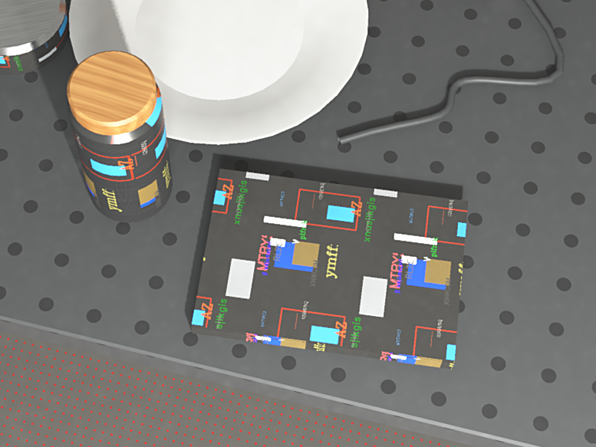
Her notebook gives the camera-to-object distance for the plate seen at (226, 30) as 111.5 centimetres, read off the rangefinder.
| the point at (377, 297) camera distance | 99.9 centimetres |
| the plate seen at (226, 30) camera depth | 111.5 centimetres |
